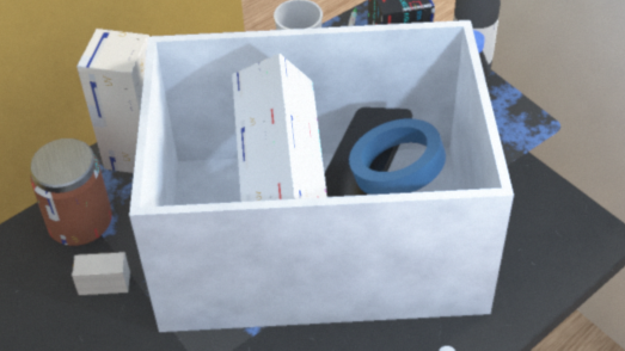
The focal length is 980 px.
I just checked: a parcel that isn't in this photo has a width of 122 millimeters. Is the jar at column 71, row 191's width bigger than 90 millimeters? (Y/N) N
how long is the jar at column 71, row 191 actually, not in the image 131 millimeters
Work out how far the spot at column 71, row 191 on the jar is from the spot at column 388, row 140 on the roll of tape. 374 millimeters
